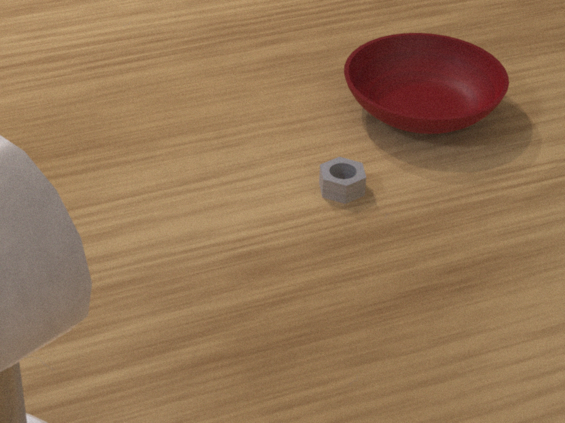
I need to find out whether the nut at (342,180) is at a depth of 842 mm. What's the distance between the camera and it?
I'd say 778 mm.
